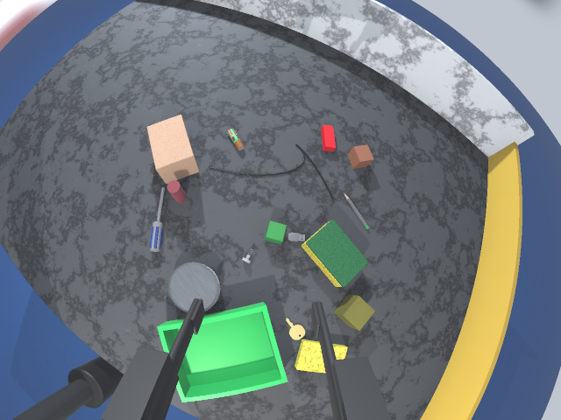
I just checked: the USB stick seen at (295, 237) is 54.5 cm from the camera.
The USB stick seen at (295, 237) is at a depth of 54.5 cm.
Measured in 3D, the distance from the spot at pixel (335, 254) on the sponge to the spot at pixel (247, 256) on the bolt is 18.6 cm.
